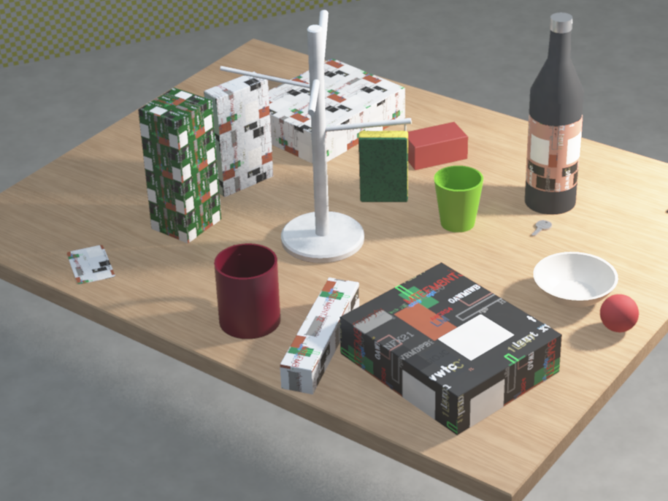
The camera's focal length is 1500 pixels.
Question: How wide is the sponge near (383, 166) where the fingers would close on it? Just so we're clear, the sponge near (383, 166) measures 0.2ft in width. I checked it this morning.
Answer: 0.2ft

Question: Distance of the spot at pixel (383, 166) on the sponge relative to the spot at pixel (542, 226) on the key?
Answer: 0.8ft

